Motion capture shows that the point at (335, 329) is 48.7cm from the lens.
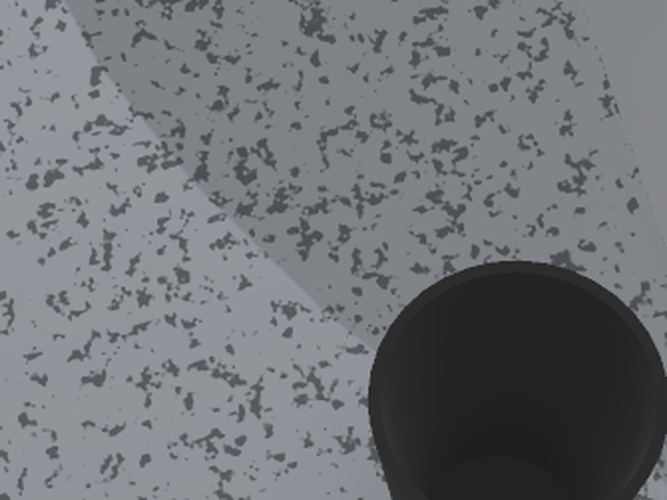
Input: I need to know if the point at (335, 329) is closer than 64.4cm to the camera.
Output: Yes
